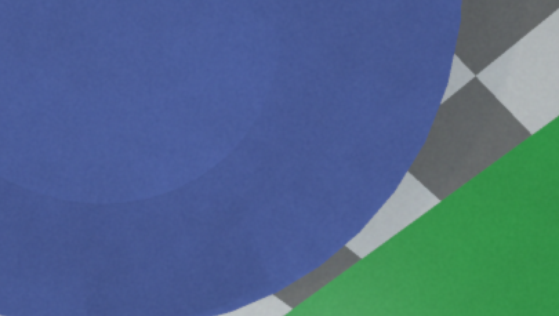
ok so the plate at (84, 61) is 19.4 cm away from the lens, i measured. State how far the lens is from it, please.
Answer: You said it's 19.4 cm.
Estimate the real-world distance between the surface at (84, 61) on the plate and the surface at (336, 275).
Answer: I get 13.3 cm.
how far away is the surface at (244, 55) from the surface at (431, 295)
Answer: It comes to 13.4 cm.
